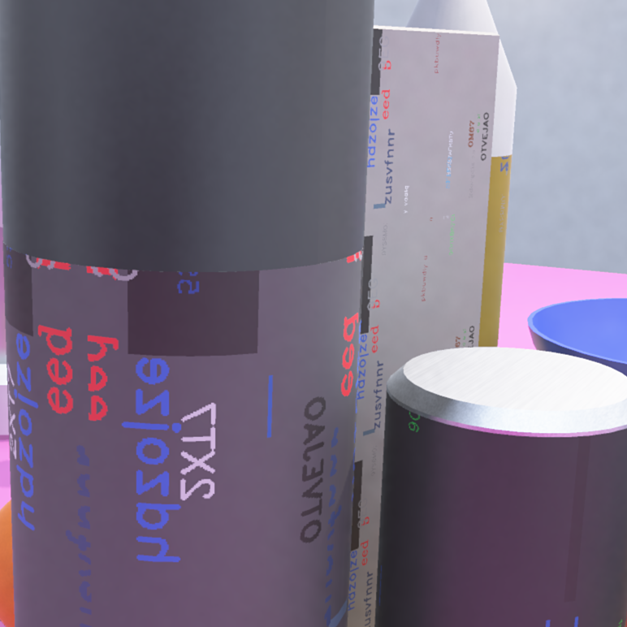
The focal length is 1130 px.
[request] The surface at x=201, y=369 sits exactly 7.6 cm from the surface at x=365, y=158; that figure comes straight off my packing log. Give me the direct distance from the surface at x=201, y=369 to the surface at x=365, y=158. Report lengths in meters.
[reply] 0.076 metres
